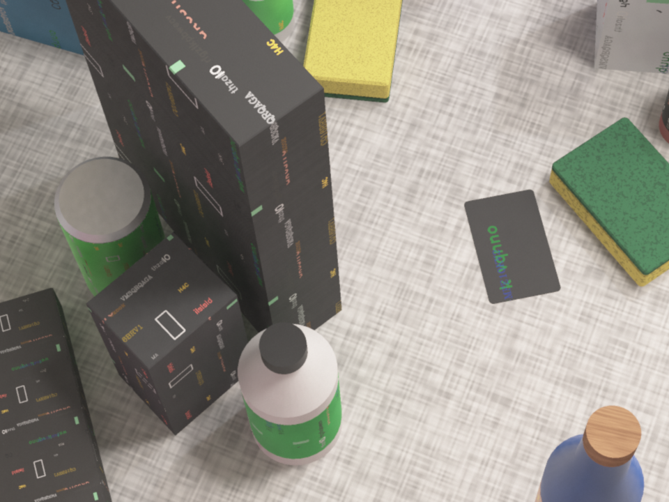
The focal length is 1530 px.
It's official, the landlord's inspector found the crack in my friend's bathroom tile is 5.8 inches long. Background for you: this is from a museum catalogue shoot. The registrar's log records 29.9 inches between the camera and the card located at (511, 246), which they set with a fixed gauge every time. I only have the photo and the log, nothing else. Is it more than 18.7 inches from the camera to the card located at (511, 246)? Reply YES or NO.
YES

